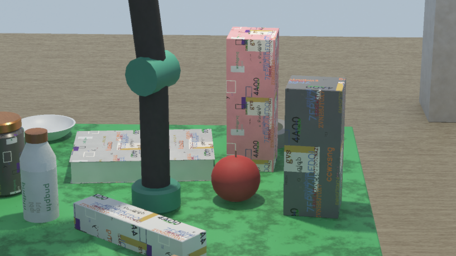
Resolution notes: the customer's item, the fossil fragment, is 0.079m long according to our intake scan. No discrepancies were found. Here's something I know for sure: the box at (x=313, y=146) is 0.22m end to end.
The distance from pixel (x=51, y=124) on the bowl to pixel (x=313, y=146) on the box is 0.66m.
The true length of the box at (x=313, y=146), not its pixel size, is 0.22m.
